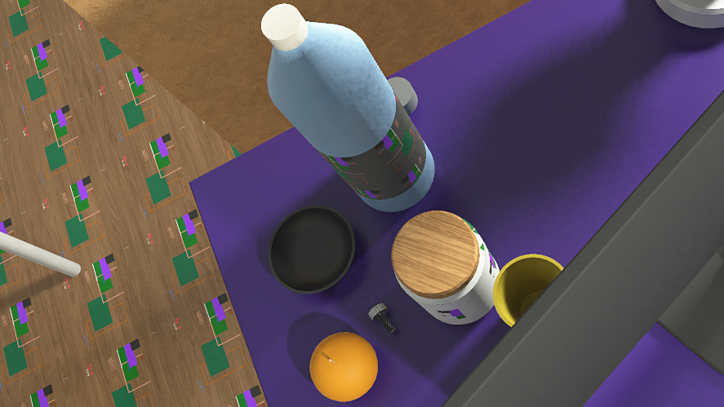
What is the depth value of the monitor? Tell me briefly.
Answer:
It's 0.518 m away.
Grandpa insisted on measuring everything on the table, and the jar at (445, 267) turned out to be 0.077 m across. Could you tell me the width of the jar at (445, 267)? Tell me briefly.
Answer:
0.077 m
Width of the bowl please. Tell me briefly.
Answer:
0.093 m wide.
